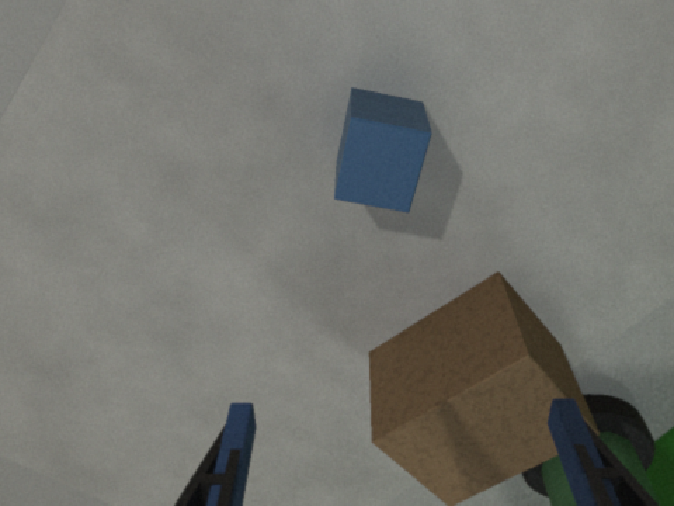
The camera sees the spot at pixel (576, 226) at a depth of 13 inches.
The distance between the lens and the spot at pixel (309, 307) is 14.3 inches.
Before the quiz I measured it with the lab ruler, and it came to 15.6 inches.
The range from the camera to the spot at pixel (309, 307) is 15.6 inches.
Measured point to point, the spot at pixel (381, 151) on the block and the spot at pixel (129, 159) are 5.8 inches apart.
